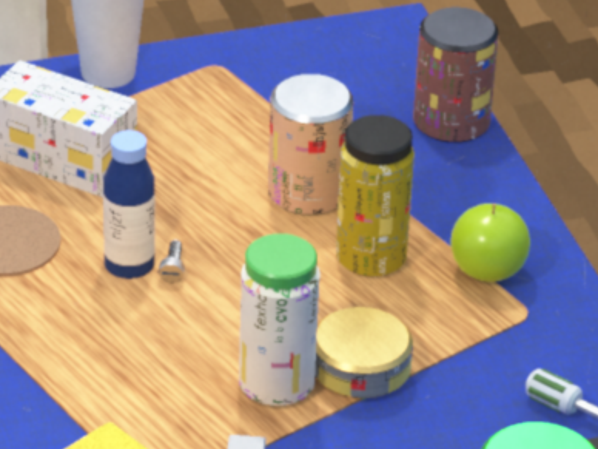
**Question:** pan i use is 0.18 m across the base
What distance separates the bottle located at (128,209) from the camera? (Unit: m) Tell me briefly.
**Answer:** Roughly 2.29 m.

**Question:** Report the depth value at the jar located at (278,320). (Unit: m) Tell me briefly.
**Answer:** Roughly 2.14 m from the viewpoint.

